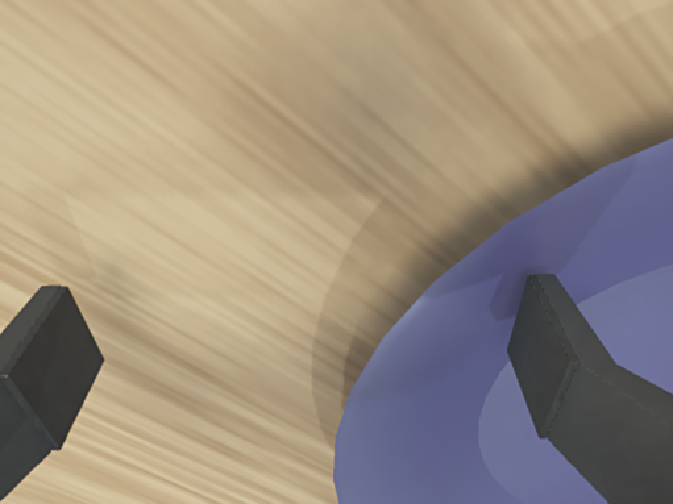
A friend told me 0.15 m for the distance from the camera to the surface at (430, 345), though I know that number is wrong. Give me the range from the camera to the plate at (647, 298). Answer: approximately 0.121 m
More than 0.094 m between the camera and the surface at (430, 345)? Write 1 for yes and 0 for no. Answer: 1
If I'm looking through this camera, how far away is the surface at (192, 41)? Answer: approximately 0.096 m
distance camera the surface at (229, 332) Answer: approximately 0.136 m
